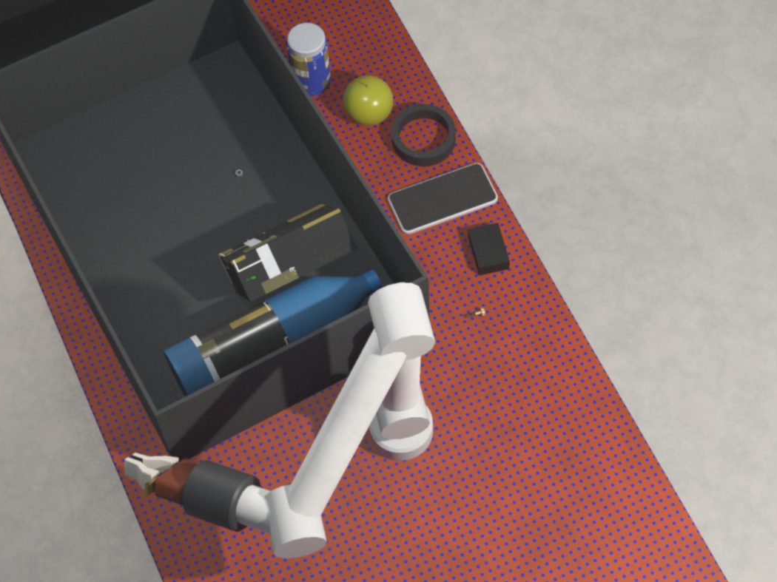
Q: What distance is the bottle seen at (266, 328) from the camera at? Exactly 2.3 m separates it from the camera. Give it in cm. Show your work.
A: Distance = 230.0 cm (as stated)
Answer: 230.0 cm
